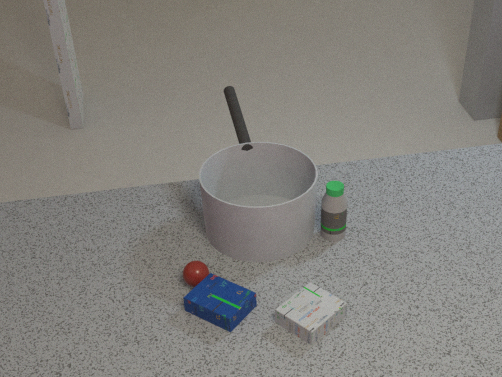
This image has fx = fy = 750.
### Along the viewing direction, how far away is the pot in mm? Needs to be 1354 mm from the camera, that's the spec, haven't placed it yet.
About 1395 mm

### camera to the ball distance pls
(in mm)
About 1185 mm

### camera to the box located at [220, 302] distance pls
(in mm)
About 1144 mm

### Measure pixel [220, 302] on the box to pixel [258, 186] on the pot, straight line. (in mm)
About 323 mm

